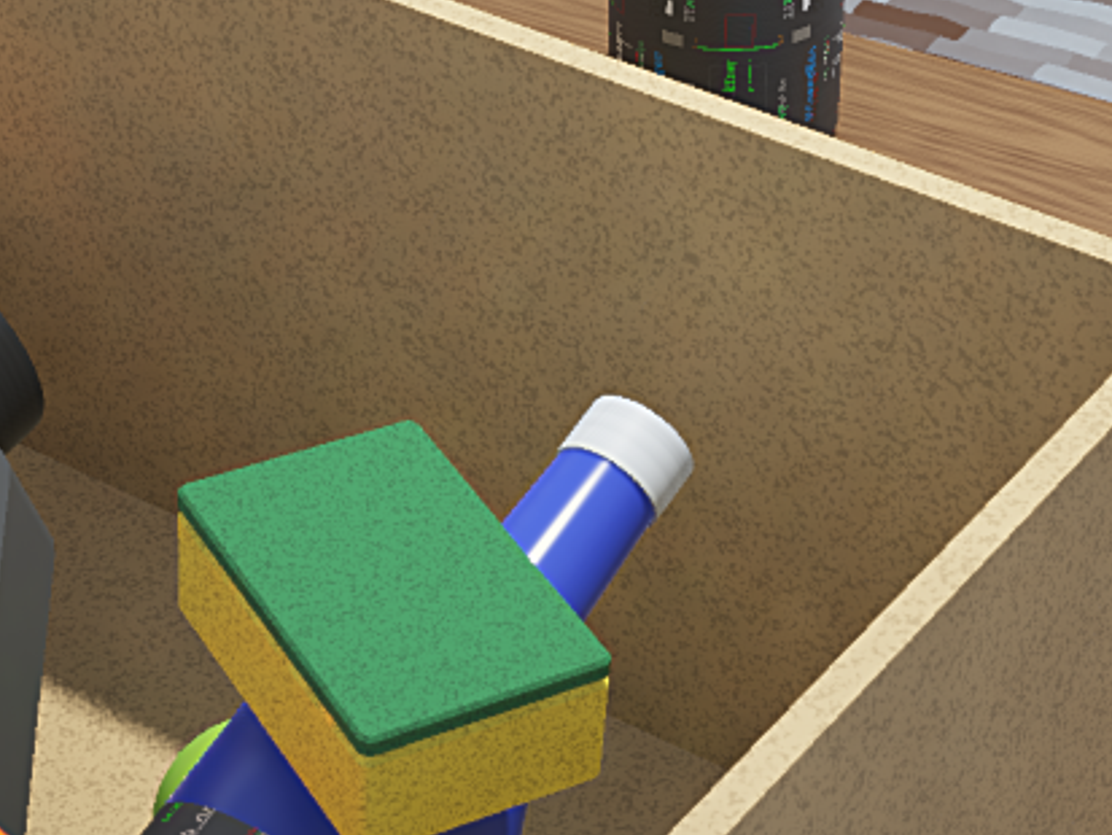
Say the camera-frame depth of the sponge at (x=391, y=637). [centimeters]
72.1 cm

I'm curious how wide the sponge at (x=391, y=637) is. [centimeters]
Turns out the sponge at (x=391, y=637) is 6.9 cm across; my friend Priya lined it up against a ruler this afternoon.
6.9 cm

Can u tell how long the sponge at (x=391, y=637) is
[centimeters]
10 cm

